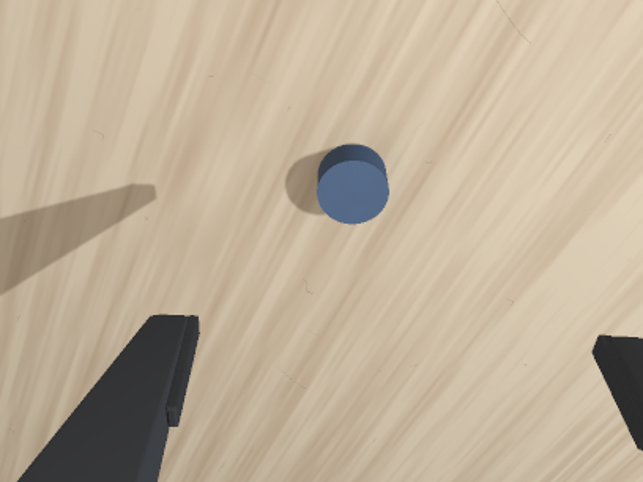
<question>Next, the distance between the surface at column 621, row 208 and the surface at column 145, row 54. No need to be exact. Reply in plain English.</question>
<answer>The Euclidean distance from the surface at column 621, row 208 to the surface at column 145, row 54 measures 18 cm.</answer>
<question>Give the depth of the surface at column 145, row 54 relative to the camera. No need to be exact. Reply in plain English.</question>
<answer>The depth of the surface at column 145, row 54 is 22 cm.</answer>
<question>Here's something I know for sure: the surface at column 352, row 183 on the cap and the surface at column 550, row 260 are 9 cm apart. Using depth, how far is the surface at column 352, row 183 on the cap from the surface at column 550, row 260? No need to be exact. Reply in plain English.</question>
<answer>The surface at column 352, row 183 on the cap and the surface at column 550, row 260 are 9 cm apart.</answer>
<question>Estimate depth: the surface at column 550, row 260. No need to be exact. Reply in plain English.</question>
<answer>In camera coordinates, the surface at column 550, row 260 has a depth of 26 cm.</answer>
